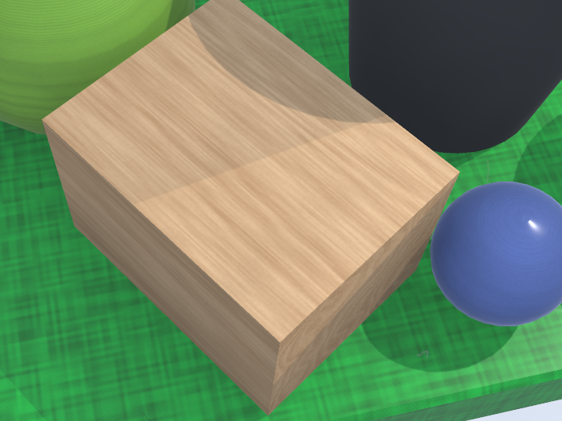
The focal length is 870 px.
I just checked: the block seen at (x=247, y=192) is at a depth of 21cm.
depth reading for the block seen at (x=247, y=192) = 21cm
